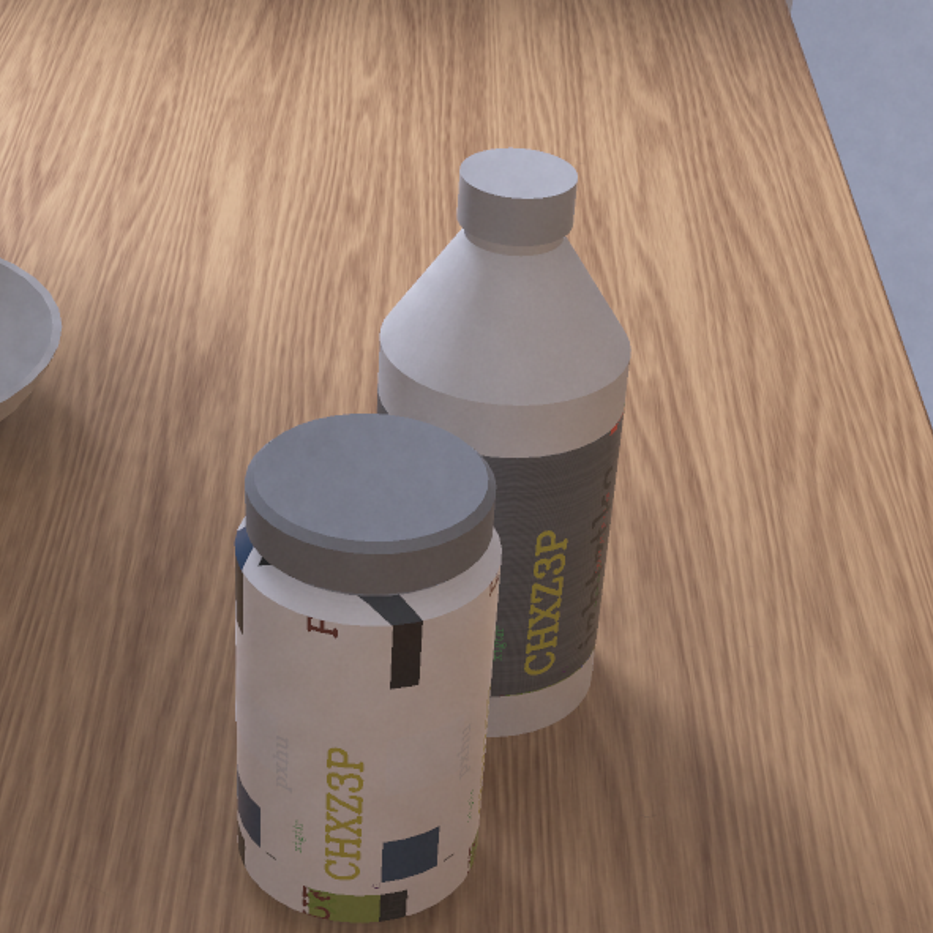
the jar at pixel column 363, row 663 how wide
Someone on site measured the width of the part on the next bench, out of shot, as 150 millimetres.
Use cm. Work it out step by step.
Distance from the camera ≈ 49.2 cm
Endpoints: (236, 668), (491, 668)
Size in pixels = 491 - 236 = 255 px
Focal length ≈ 2060 px
Physical size = distance from the camera * size in pixels / focal length = 49.2 * 255 / 2060 = 6.1 cm
